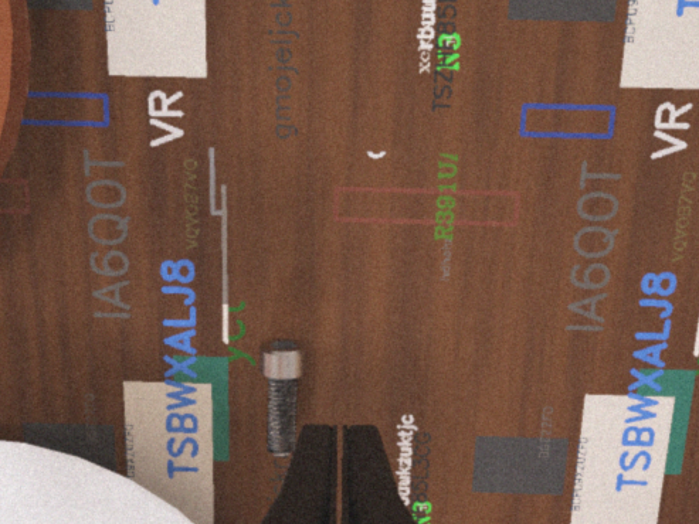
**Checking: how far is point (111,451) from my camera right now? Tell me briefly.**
The distance between the lens and point (111,451) is 238 mm.

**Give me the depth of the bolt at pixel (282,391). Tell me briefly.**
The bolt at pixel (282,391) is at a depth of 222 mm.

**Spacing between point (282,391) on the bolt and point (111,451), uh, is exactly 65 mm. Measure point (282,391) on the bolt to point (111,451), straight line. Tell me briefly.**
A straight line from point (282,391) on the bolt to point (111,451) would be 65 mm long.

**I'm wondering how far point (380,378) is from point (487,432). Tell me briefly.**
Measured in 3D, the distance from point (487,432) to point (380,378) is 40 mm.

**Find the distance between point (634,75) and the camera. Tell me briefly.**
The range from the camera to point (634,75) is 206 mm.

